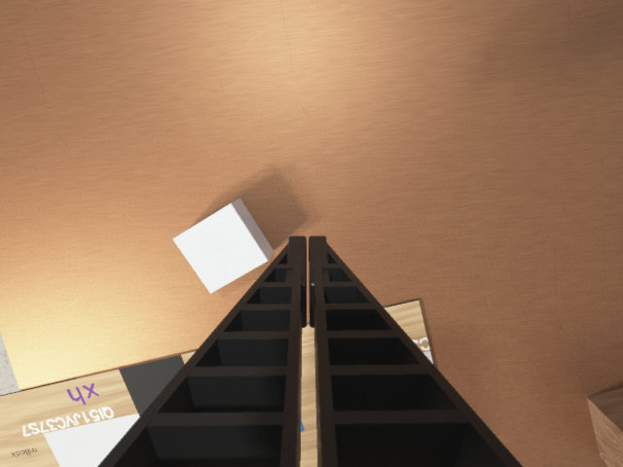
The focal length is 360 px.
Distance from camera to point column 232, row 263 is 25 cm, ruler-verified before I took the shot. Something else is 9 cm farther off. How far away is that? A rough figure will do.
34 cm
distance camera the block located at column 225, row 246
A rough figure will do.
25 cm
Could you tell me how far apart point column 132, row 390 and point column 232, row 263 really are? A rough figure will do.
16 cm
